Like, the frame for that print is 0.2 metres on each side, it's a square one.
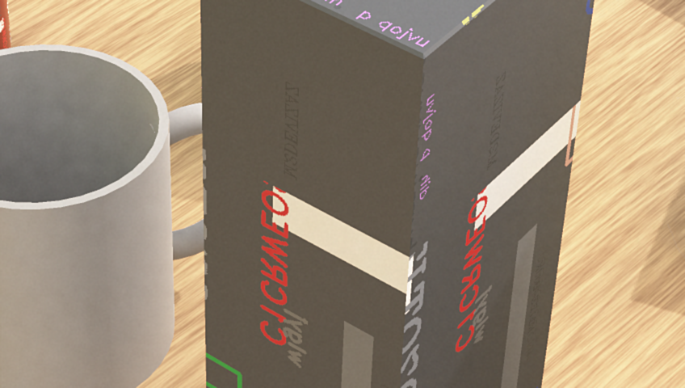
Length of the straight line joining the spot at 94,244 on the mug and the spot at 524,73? 0.173 metres.
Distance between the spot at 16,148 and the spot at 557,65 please 0.234 metres.
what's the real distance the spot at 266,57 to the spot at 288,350 0.096 metres.
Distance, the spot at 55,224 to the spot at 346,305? 0.125 metres.
